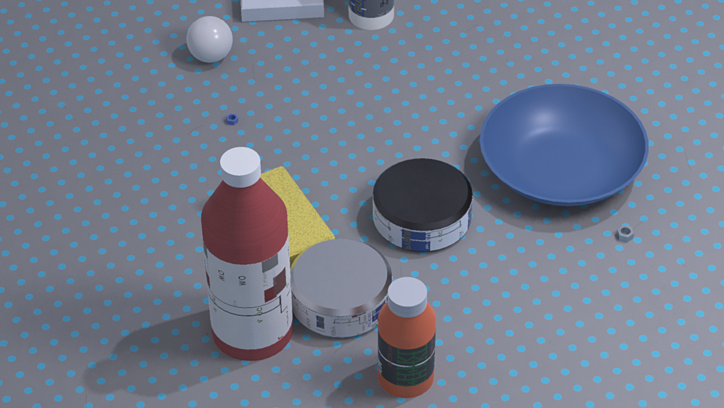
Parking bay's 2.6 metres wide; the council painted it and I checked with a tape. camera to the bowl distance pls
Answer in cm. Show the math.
True span ≈ 14.5 cm
Opposite edges: (480, 144), (648, 144)
Apparent span = 648 − 480 = 168 px
Focal length ≈ 1970 px
Distance from the camera = focal length × true span / apparent span = 1970 × 14.5 / 168 = 170.0 cm
